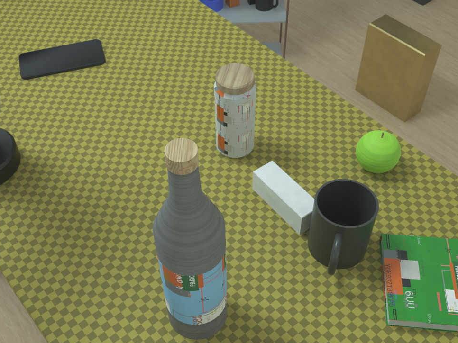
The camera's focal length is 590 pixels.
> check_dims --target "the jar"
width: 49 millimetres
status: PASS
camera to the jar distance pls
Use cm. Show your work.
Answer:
True size = 4.9 cm (from the question)
Edge pixels: (215, 110), (255, 110)
Apparent size = 255 − 215 = 40 px
Depth = focal length × true size ÷ apparent size = 590 × 4.9 ÷ 40 = 72.3 cm
